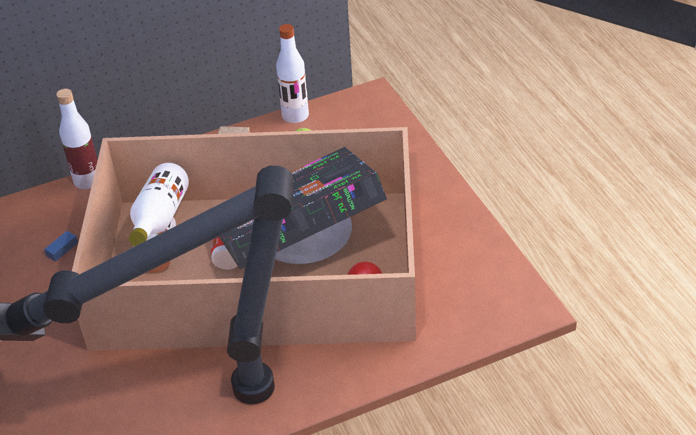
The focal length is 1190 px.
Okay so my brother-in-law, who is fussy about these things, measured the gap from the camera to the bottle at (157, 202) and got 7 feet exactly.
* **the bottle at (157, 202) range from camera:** 7 feet
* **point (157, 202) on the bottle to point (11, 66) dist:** 2 feet
